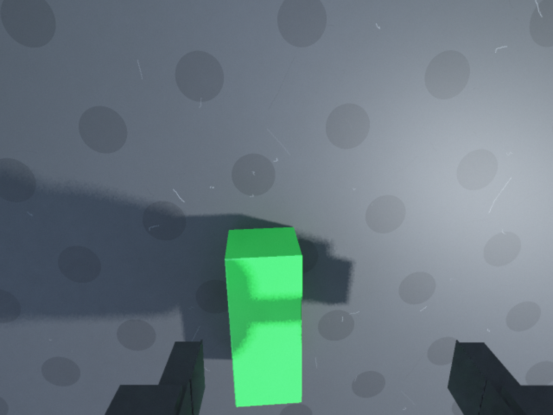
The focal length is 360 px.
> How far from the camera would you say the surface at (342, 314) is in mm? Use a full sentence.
Seen from the camera, the surface at (342, 314) lies at a depth of 200 millimeters.
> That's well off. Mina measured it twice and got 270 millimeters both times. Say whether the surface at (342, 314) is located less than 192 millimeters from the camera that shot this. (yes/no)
no
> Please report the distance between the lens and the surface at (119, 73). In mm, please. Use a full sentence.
The camera sees the surface at (119, 73) at a depth of 206 millimeters.
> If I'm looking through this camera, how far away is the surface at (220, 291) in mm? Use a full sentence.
The distance between the lens and the surface at (220, 291) is 257 millimeters.
